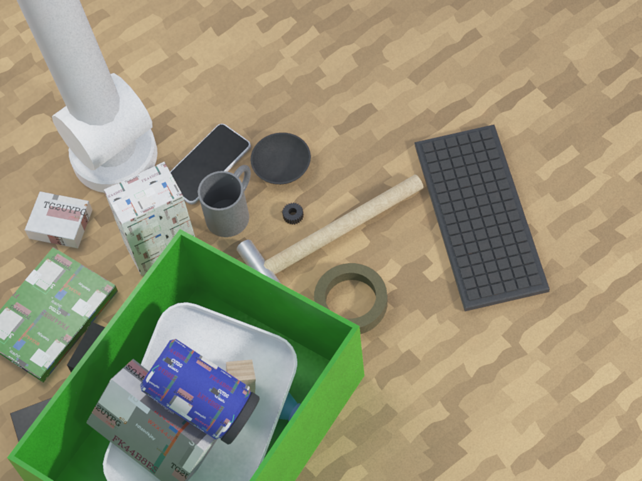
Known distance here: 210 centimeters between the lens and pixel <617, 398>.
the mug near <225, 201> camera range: 229 centimeters.
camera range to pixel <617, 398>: 210 centimeters.
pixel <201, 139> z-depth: 236 centimeters.
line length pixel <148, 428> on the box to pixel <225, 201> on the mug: 46 centimeters.
